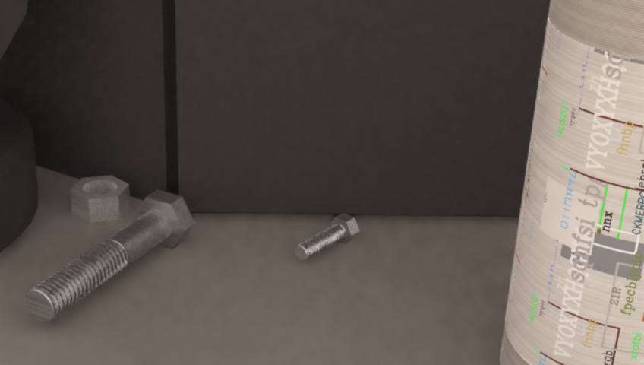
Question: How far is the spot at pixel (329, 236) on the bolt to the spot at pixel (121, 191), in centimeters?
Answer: 8.3cm

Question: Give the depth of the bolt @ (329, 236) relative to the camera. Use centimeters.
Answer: 37.4cm

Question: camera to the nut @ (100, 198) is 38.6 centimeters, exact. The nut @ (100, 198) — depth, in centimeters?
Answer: 38.6cm

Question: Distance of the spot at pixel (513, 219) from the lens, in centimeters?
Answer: 40.7cm

